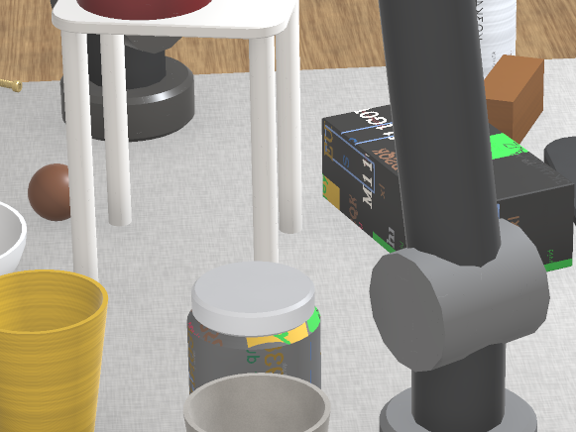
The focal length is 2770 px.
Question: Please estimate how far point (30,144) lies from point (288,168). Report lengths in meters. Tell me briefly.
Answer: Looks like 0.25 m.

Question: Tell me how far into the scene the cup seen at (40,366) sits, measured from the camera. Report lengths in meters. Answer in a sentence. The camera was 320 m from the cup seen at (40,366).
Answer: That 320 m doesn't fit this picture. I'd estimate 1.58 m.

